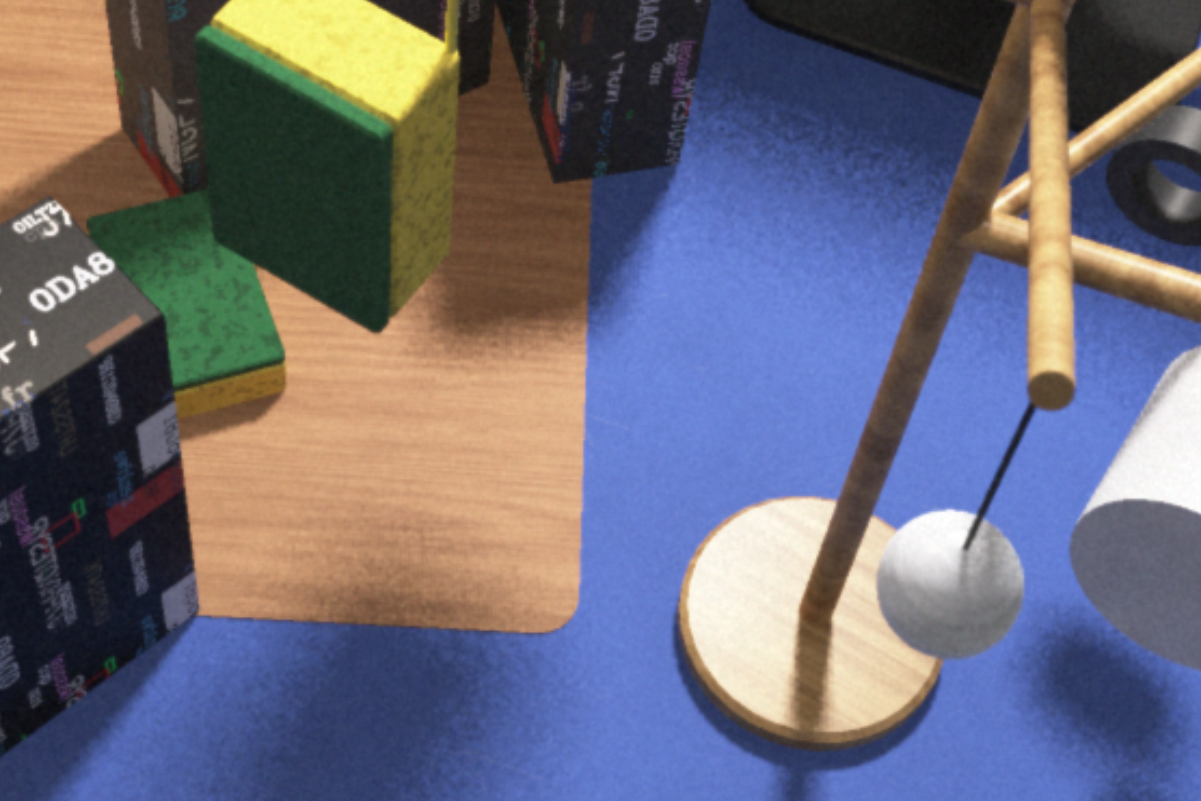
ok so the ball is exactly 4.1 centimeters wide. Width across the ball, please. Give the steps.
Actual span = 4.1 cm (as stated)
There's nothing to calculate: the width is 4.1 cm.
